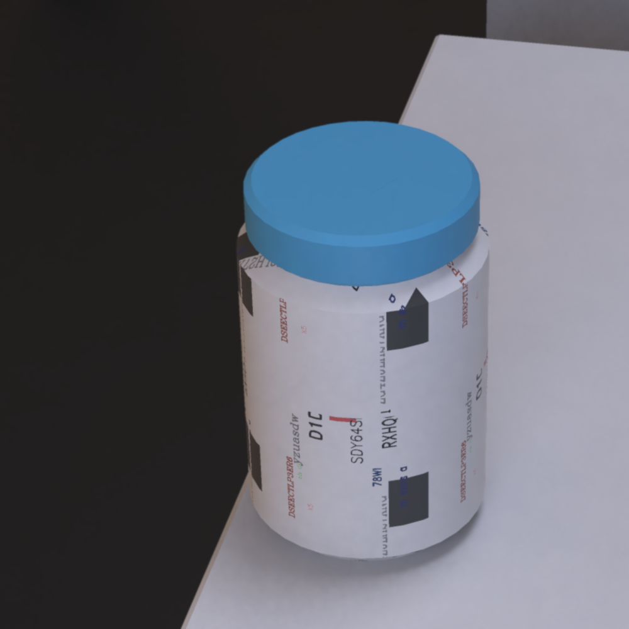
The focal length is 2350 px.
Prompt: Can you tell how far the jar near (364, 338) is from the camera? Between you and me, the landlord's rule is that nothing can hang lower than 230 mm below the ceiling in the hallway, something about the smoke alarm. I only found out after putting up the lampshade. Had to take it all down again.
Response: 587 mm

